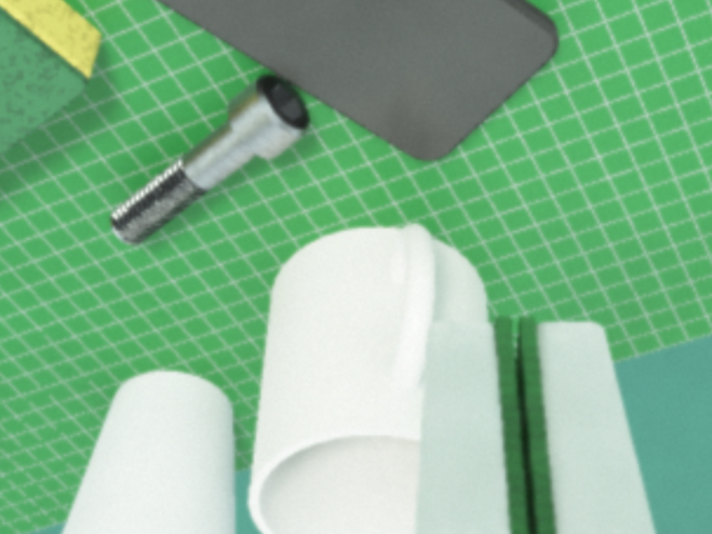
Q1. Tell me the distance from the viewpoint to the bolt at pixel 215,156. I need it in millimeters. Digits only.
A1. 431

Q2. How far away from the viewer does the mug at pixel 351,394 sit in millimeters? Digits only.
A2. 424

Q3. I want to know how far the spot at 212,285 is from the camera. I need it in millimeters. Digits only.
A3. 504

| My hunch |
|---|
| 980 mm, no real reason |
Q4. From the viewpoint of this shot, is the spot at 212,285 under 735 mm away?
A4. Yes.

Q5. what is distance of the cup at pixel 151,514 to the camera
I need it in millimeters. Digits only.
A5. 482

